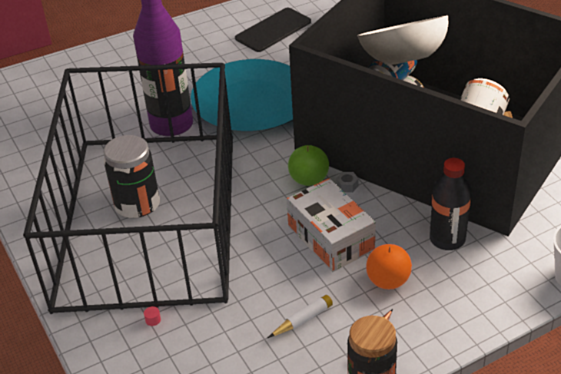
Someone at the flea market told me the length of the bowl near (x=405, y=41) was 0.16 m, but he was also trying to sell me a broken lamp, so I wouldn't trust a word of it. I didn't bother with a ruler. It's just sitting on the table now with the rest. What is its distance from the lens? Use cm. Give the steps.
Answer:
Real span: about 13.0 cm
Endpoints: (367, 51), (445, 34)
Apparent span = sqrt((445 - 367)^2 + (51 - 34)^2) = 80 px
Focal length: about 960 px
Distance = focal length * real span / apparent span = 960 * 13.0 / 80 = 156.0 cm
